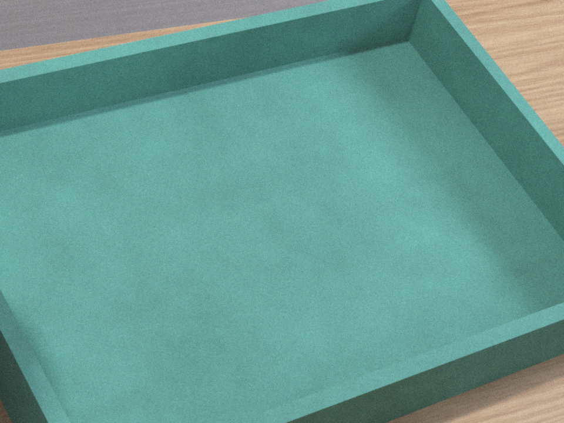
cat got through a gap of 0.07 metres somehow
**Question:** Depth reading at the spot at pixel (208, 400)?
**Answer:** 0.54 metres

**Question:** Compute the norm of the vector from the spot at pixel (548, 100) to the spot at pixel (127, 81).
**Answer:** 0.21 metres

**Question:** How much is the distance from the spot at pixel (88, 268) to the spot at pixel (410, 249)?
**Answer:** 0.13 metres

